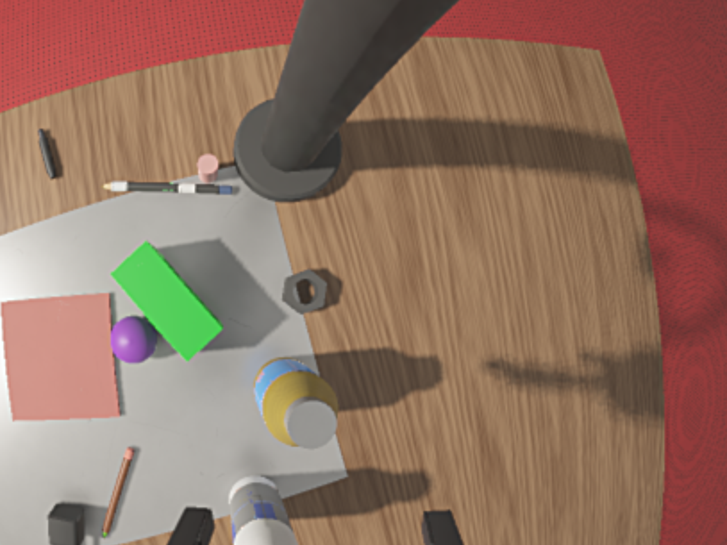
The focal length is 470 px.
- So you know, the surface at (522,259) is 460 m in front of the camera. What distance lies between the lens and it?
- It looks closer to 456 millimetres, so I'd double-check that 460 m.
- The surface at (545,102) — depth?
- 479 millimetres
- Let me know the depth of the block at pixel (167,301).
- 301 millimetres
